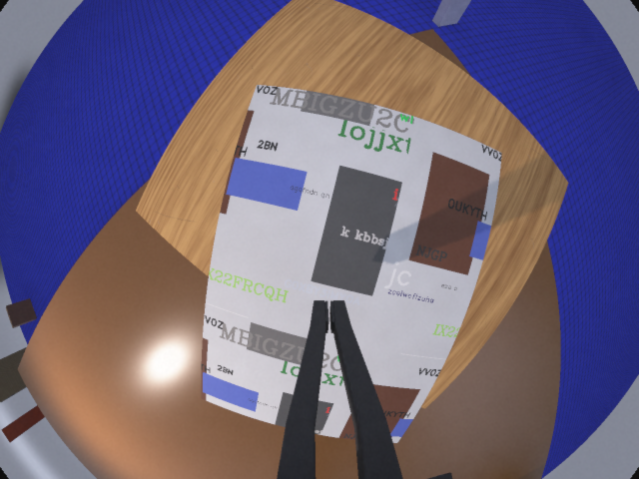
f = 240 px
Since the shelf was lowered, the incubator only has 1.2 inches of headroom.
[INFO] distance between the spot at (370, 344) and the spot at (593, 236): 76 inches
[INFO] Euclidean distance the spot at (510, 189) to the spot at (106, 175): 68 inches
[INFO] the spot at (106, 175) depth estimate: 41 inches
